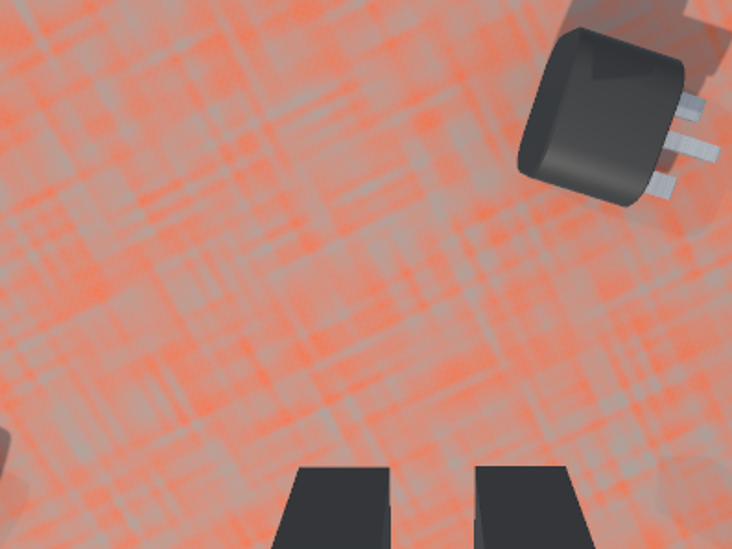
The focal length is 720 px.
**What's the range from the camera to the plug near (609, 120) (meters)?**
0.161 meters

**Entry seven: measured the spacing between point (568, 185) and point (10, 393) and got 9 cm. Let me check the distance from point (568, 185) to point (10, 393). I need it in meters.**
0.09 meters

